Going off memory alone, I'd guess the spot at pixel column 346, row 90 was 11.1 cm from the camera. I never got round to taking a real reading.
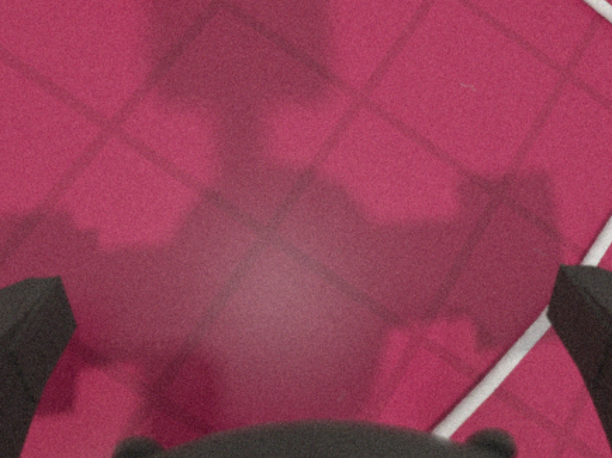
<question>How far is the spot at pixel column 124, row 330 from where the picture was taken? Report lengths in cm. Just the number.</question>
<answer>12.7</answer>
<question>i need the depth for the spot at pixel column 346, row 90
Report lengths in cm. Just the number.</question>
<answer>15.2</answer>
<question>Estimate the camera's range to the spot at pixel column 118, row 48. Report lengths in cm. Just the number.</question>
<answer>14.2</answer>
